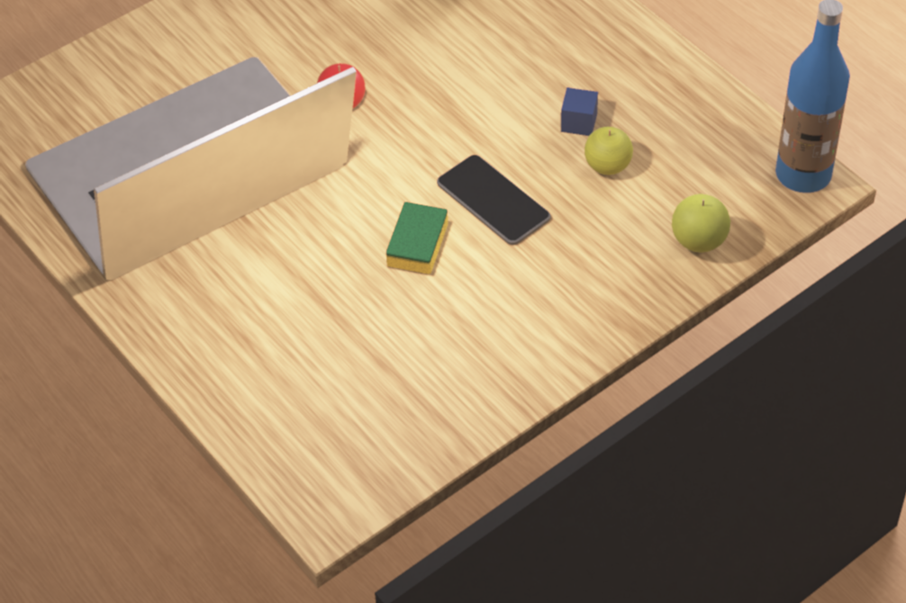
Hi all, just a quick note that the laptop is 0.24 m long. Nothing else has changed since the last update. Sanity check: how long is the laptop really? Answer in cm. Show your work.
Actual size = 24.0 cm (from the question)
No estimate is needed, so the answer is 24.0 cm.
